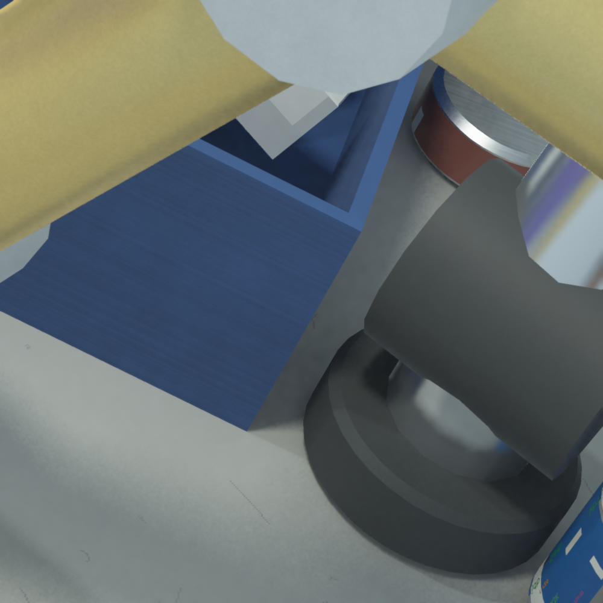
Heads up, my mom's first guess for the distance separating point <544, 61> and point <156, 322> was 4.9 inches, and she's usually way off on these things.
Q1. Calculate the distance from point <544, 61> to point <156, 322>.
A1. About 14.2 inches

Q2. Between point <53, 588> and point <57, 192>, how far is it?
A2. About 8.8 inches

